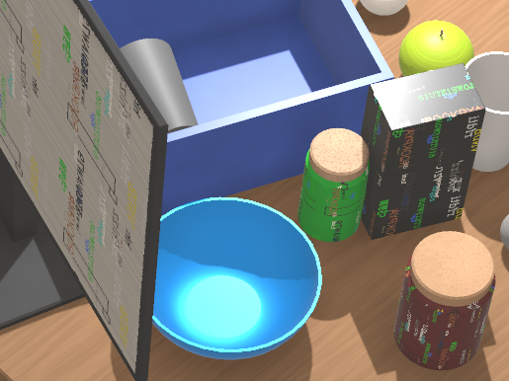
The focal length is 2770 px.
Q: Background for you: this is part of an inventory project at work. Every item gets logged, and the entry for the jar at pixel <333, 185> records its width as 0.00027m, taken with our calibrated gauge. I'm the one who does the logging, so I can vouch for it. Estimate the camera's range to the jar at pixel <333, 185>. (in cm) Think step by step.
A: 0.00027m can't be right, so I'll go by the picture.
True size: about 6.1 cm
Edge pixels: (302, 180), (365, 189)
Size in pixels = sqrt((365 - 302)^2 + (189 - 180)^2) = 64 px
Distance from the camera = focal length * true size / size in pixels = 2770 * 6.1 / 64 = 264.0 cm
